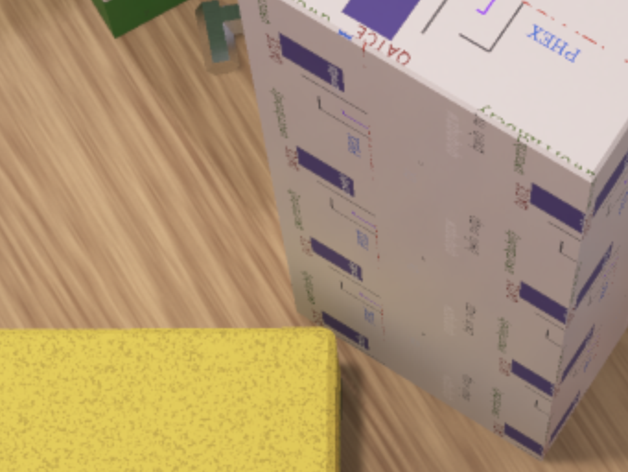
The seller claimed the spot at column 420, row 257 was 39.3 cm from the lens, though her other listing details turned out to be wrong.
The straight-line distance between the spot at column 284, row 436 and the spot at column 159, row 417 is 3.1 cm.
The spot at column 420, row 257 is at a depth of 49 cm.
